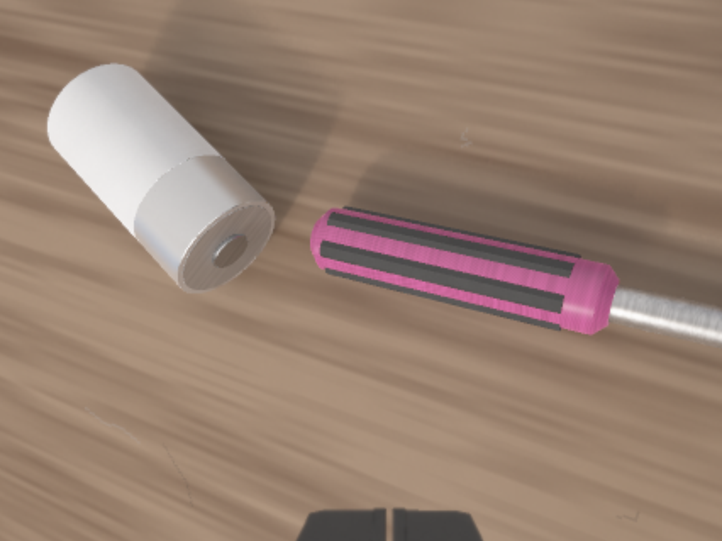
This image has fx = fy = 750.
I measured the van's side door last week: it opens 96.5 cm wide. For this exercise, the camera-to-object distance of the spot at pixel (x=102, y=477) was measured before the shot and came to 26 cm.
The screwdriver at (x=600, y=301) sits 18.4 cm from the camera.
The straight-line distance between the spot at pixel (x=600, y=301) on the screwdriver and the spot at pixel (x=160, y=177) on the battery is 12.5 cm.
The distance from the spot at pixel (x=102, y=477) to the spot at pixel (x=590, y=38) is 21.1 cm.
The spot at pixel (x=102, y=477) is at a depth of 26 cm.
